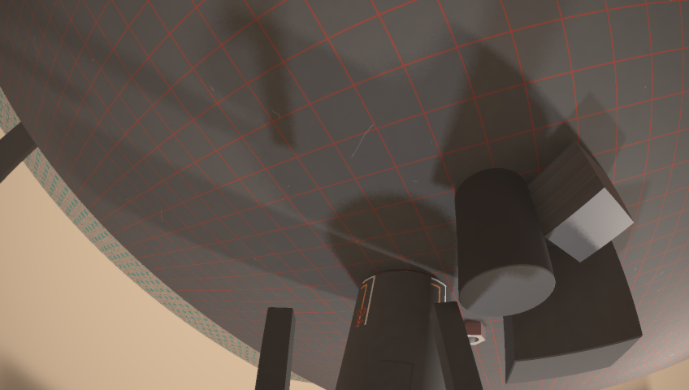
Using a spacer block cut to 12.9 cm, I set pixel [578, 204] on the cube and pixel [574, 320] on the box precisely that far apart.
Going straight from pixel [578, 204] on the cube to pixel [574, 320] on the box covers 12.9 cm.
